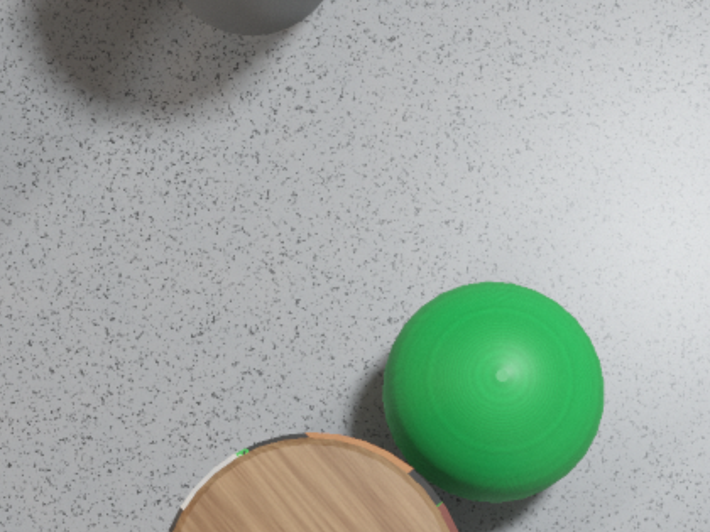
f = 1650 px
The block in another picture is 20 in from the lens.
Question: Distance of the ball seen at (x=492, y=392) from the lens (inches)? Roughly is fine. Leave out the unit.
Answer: 18

